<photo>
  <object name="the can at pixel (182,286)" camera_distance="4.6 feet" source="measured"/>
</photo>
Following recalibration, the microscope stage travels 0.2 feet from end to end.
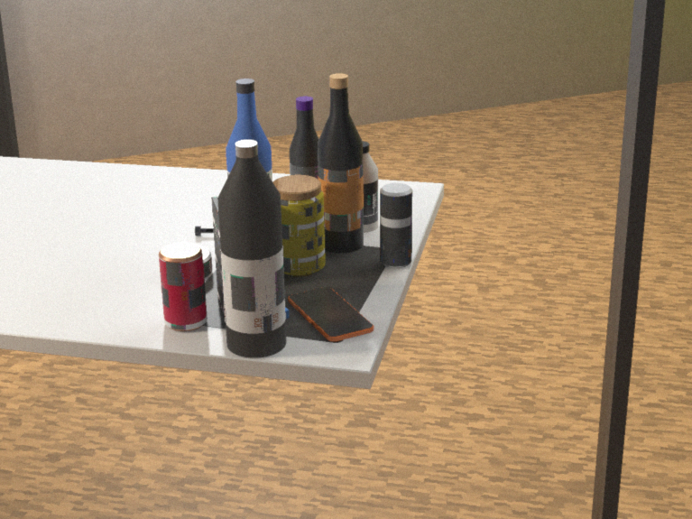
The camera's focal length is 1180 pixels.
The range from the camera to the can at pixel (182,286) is 4.6 feet.
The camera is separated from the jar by 5 feet.
